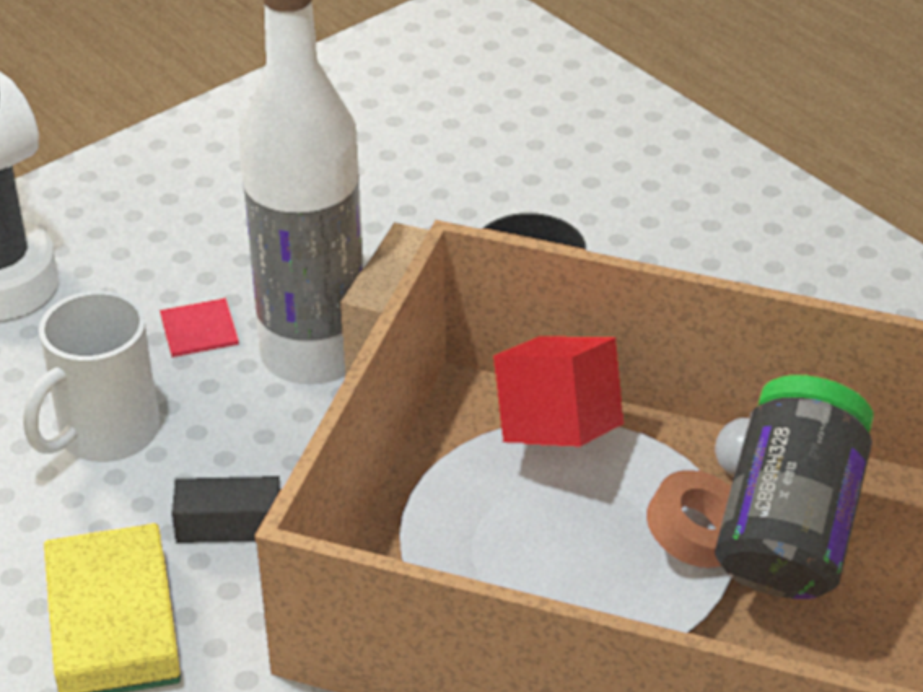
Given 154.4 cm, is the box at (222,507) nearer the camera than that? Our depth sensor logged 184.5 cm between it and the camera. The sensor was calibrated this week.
no
